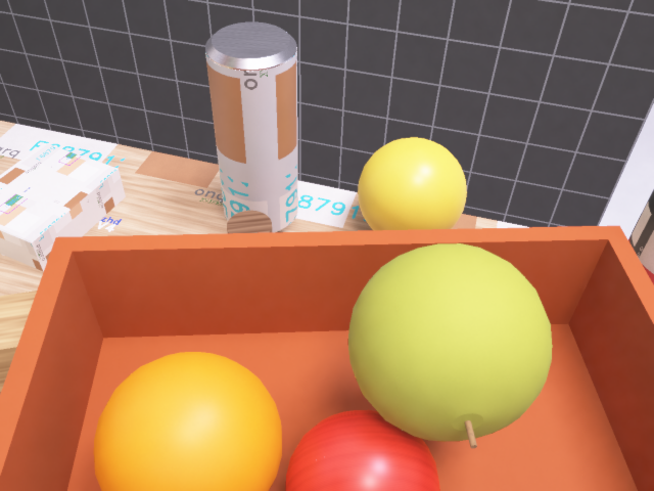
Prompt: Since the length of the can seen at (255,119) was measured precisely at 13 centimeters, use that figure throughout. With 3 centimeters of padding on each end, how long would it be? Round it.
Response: That comes to 19 centimeters.

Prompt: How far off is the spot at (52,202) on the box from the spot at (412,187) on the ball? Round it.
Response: It comes to 26 centimeters.

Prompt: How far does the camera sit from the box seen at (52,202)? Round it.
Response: Depth: 47 centimeters.

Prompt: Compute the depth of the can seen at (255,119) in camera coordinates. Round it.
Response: The camera is 41 centimeters from the can seen at (255,119).

